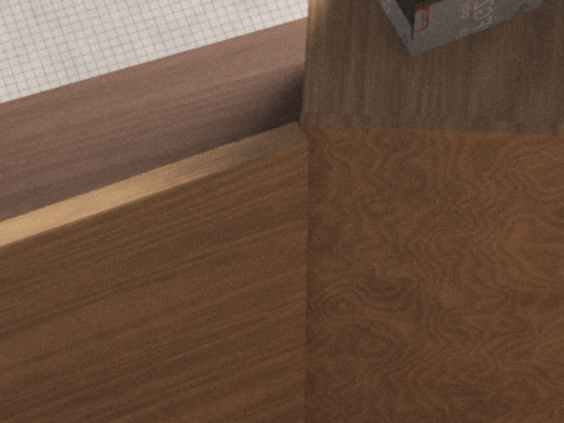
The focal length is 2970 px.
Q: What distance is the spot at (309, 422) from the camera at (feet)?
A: 5.5
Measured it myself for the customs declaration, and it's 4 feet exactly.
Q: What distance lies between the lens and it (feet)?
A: 4
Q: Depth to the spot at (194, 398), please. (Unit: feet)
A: 3.8
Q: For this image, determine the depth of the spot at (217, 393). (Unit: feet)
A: 3.8
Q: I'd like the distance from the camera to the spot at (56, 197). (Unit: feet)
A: 4.6
